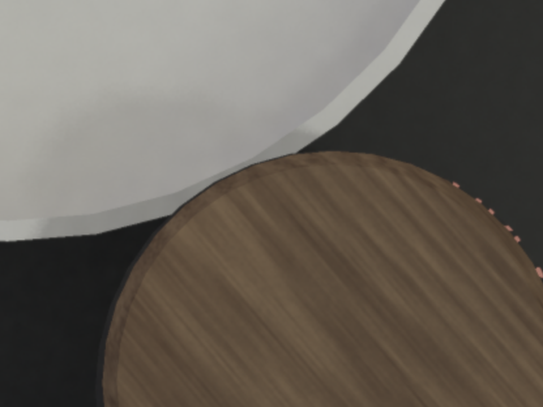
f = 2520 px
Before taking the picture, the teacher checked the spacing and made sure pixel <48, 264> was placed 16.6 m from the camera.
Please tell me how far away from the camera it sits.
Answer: That 16.6 m doesn't fit this picture. I'd estimate 16.6 in.
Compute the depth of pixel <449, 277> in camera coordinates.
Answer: ~12.6 in
